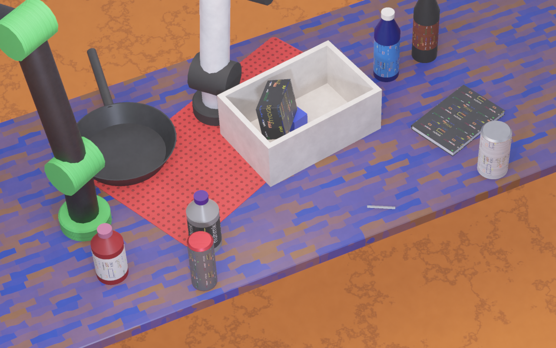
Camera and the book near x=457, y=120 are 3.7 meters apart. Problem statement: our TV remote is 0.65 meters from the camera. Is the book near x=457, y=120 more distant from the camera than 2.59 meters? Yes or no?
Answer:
Yes
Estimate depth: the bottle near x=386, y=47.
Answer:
3.73 meters
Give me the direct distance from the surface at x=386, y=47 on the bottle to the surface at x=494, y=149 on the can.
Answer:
0.43 meters
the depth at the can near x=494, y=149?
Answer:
3.49 meters
